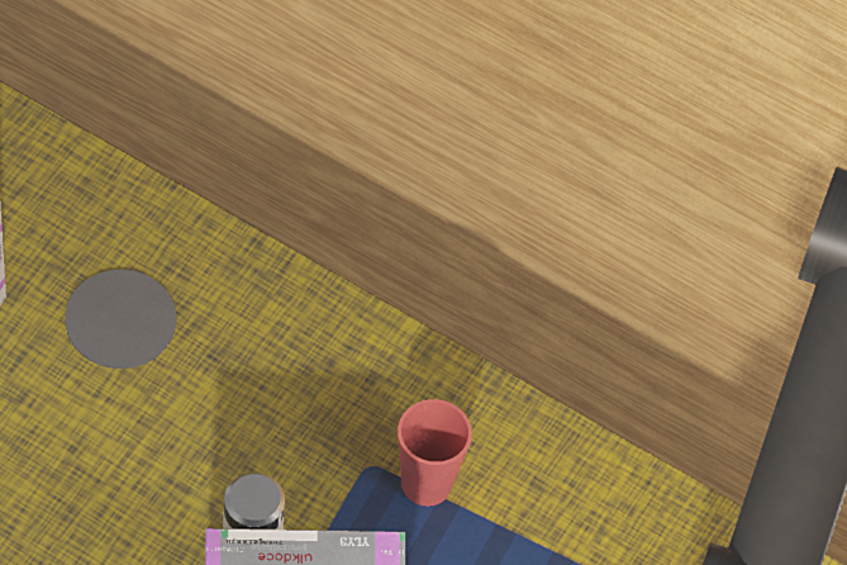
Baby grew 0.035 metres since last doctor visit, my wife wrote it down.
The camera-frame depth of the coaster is 3.5 metres.
